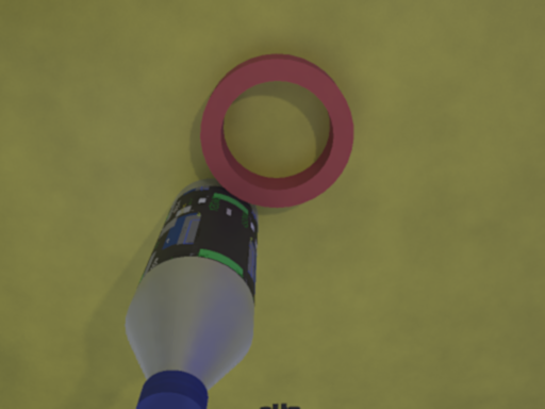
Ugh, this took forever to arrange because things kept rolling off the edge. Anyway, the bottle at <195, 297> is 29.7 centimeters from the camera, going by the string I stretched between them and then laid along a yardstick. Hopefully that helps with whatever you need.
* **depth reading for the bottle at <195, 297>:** 29.7 centimeters
